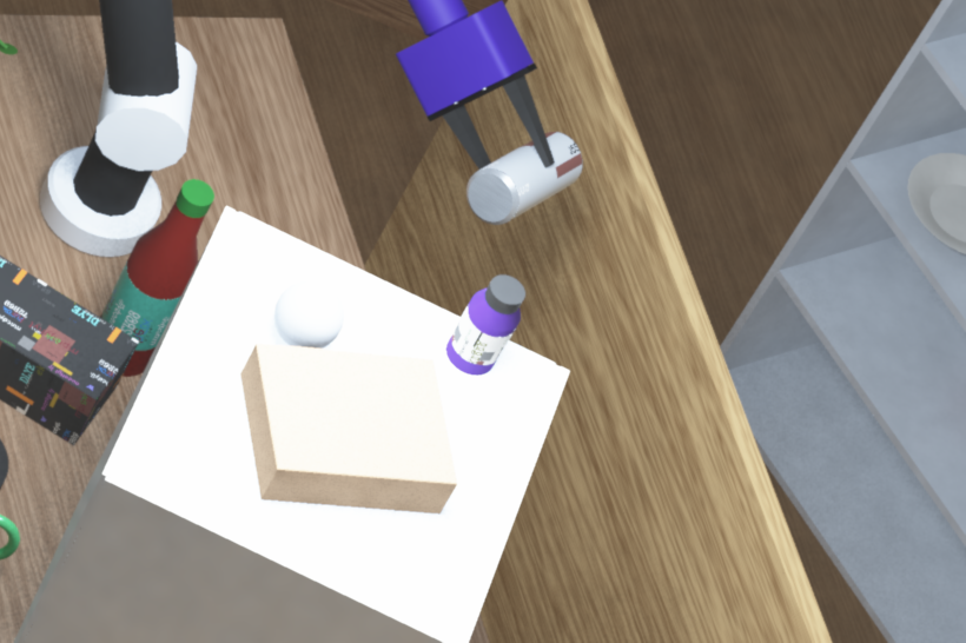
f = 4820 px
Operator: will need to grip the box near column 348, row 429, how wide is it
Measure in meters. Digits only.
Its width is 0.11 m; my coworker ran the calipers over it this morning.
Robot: 0.11
